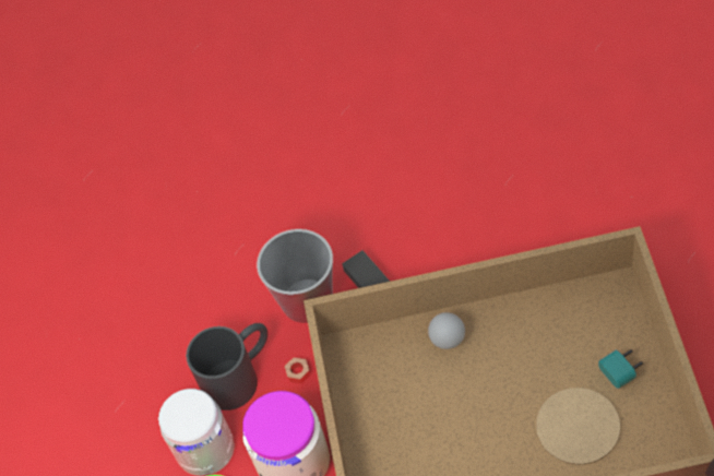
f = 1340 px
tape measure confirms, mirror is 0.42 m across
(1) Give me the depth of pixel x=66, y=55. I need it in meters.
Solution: Maybe 1.91 m.
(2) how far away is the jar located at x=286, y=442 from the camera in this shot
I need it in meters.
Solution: 1.42 m.
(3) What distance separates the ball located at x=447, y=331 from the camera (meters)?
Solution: Around 1.54 m.
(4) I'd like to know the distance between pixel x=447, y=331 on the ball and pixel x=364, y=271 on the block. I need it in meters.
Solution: Around 0.15 m.
